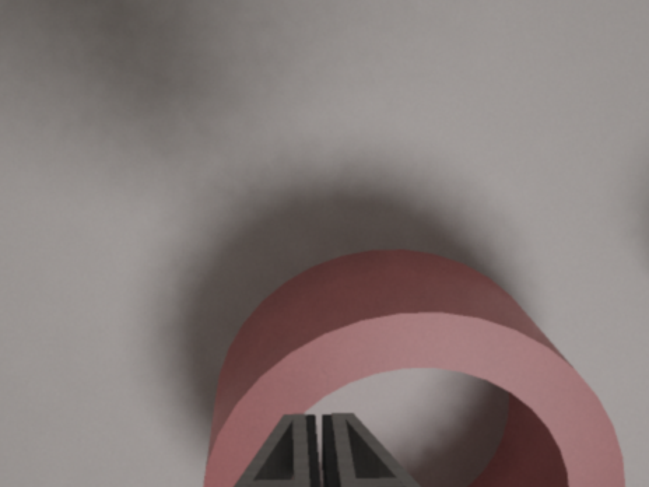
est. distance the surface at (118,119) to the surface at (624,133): 5.5 inches
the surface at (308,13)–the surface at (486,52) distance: 1.9 inches
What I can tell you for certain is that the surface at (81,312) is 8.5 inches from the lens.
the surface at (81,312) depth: 8.5 inches
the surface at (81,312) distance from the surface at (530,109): 5.5 inches
